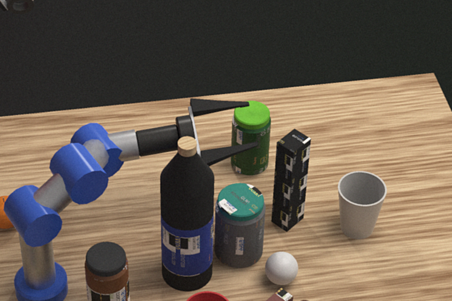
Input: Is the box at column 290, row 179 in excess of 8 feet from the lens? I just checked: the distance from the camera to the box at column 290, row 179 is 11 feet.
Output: yes
